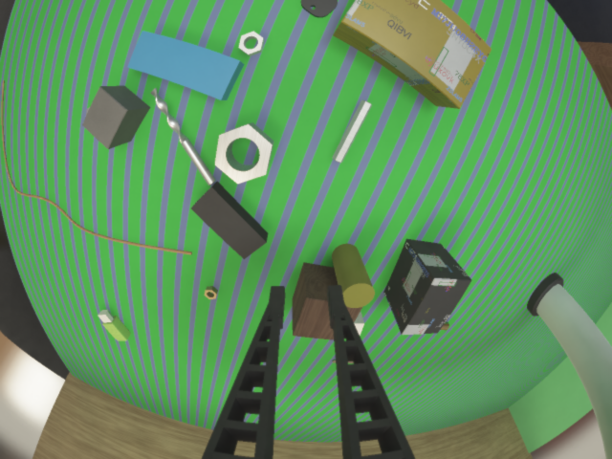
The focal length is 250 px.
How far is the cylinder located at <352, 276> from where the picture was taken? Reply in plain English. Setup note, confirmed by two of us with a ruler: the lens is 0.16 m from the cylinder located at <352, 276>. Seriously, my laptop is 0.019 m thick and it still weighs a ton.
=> The cylinder located at <352, 276> is at a depth of 0.16 m.
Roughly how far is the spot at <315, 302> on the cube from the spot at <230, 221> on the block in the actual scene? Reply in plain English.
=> The straight-line distance between the spot at <315, 302> on the cube and the spot at <230, 221> on the block is 0.079 m.
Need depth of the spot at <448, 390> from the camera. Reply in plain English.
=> In camera coordinates, the spot at <448, 390> has a depth of 0.377 m.
